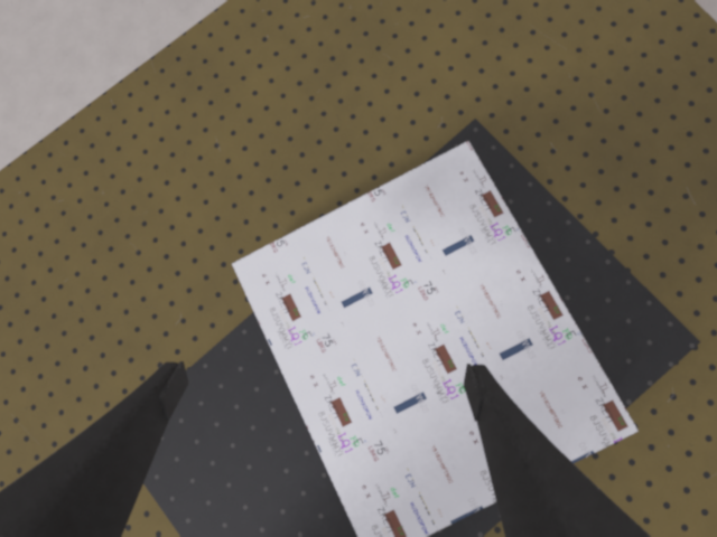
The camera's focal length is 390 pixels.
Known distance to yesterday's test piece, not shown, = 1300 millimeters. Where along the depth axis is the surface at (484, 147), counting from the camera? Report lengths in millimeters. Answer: 282
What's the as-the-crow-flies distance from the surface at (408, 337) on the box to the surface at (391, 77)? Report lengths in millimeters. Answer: 196
